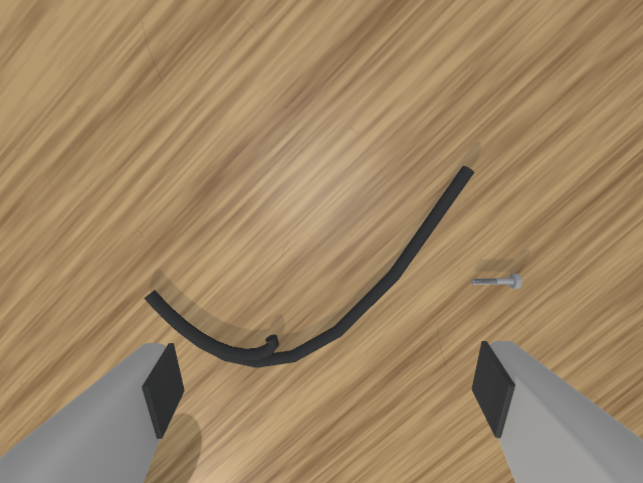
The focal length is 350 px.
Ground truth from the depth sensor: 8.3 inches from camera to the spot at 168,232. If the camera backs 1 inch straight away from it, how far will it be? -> That would be 9.3 inches.
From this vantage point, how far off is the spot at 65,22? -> The depth of the spot at 65,22 is 7.3 inches.
